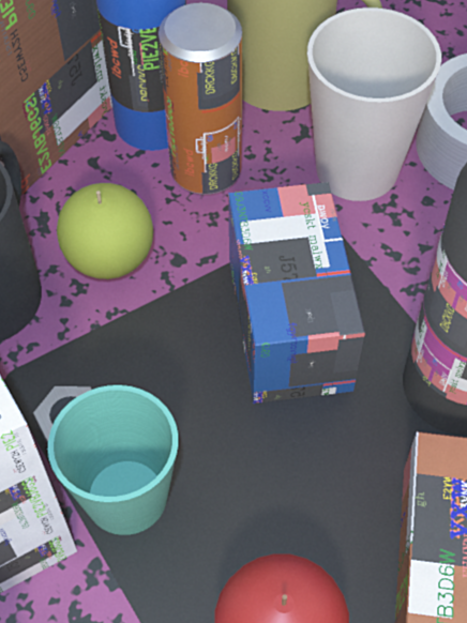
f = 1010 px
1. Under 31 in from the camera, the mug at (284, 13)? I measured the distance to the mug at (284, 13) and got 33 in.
no
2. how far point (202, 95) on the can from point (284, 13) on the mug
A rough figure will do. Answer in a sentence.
The vector from point (202, 95) on the can to point (284, 13) on the mug has a length of 5 in.
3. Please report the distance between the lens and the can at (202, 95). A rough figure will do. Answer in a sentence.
The can at (202, 95) has a depth from the camera of 30 in.
